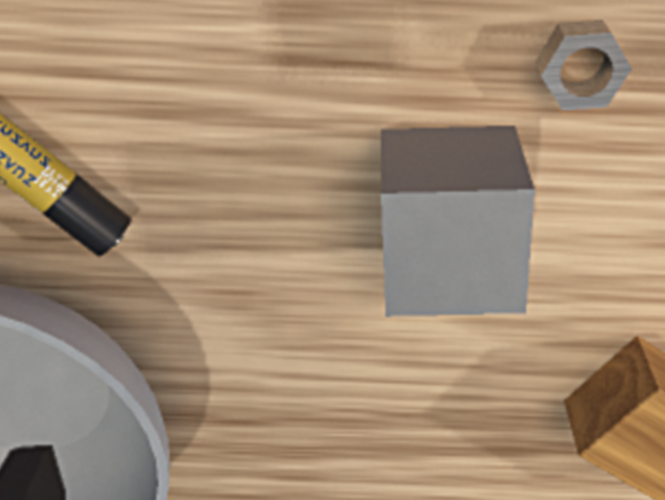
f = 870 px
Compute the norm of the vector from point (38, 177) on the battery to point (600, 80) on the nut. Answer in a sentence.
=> It comes to 147 millimetres.
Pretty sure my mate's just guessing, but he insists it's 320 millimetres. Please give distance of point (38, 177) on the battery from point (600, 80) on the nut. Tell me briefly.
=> Approximately 147 millimetres.
